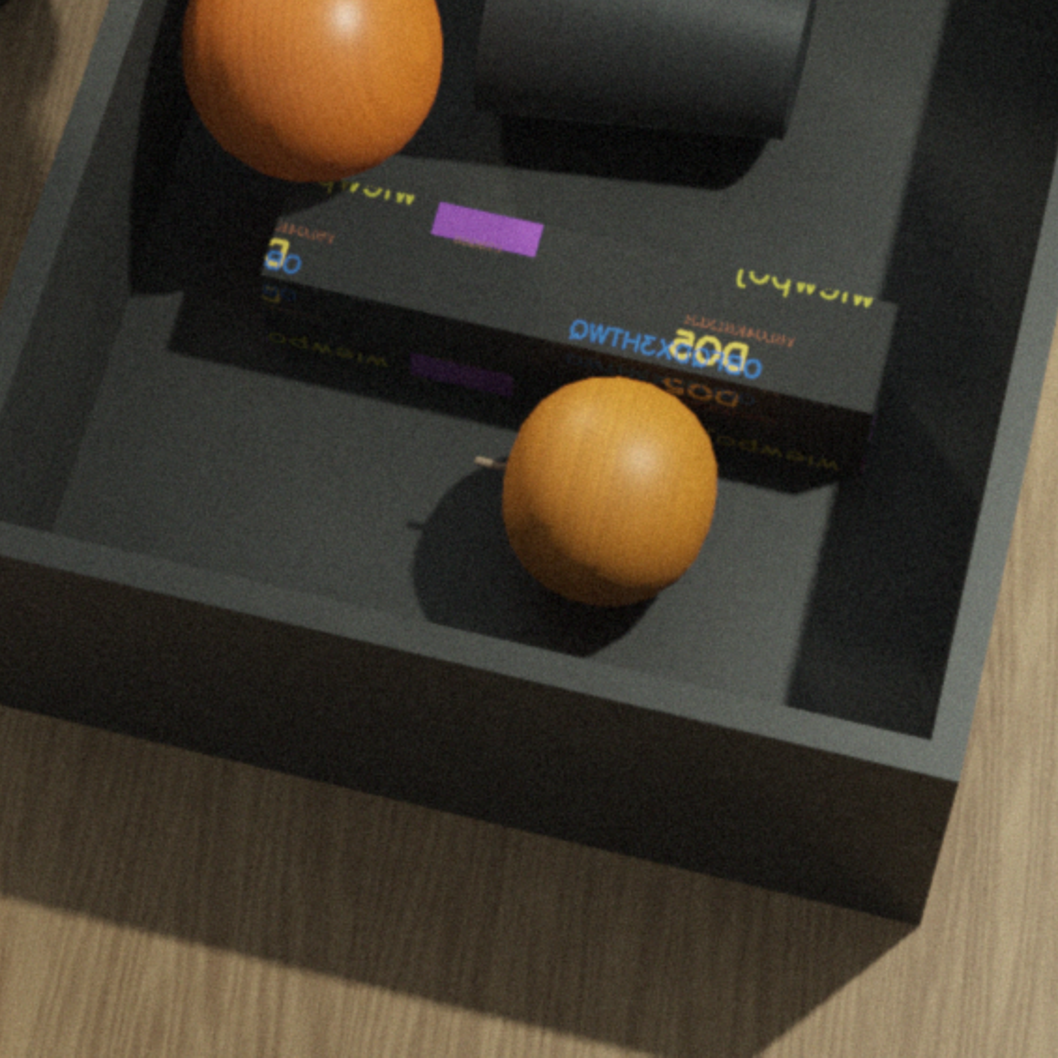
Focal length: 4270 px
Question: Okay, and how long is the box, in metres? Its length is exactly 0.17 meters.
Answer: 0.17 meters.

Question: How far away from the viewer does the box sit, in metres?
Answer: 1.15 meters.

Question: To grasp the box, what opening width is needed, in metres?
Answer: 0.04 meters.

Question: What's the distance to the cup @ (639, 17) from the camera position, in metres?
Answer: 1.18 meters.

